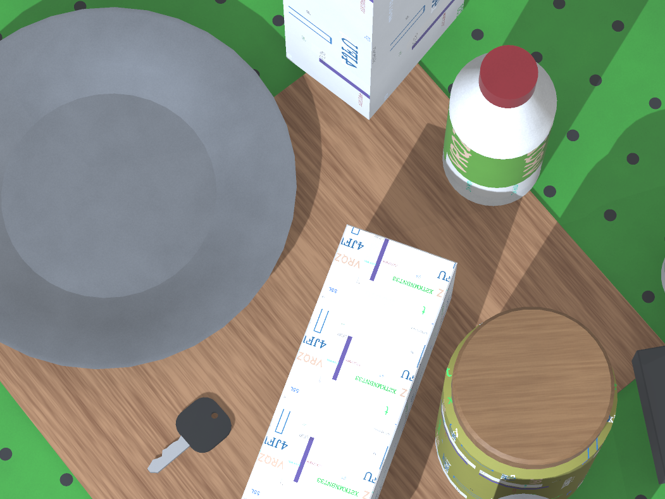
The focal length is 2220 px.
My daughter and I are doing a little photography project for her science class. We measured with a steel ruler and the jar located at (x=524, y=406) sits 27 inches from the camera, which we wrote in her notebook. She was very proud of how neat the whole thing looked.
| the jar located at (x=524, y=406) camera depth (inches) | 27 |
